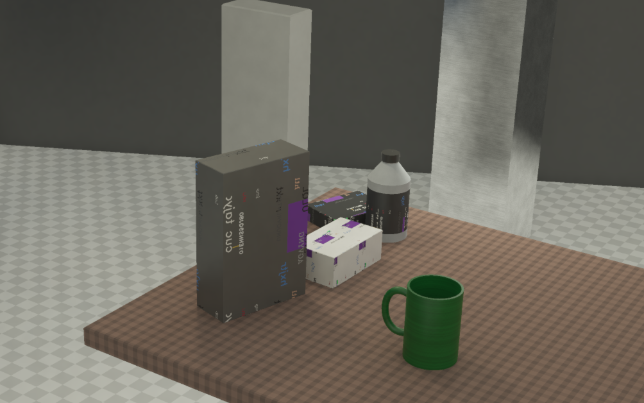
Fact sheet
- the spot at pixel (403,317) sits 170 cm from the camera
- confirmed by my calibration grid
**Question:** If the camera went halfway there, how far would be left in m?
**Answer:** 0.85 metres.

